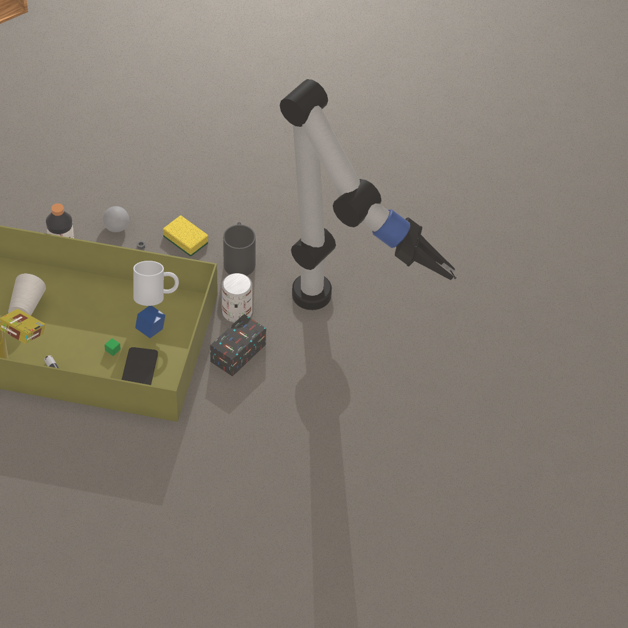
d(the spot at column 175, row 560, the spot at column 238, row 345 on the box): 0.58 m
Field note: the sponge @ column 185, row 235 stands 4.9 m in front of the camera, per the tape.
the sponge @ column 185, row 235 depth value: 4.9 m
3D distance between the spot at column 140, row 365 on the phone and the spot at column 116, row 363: 0.06 m
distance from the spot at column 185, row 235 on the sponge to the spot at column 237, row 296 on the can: 0.3 m
